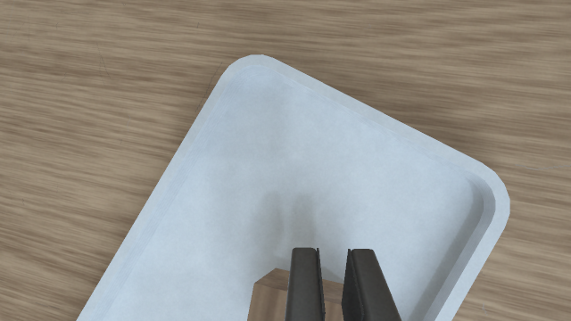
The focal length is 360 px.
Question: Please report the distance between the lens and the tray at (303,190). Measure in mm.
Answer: 188 millimeters

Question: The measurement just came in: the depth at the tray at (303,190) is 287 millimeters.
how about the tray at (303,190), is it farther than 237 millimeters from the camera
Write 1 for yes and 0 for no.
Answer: 1

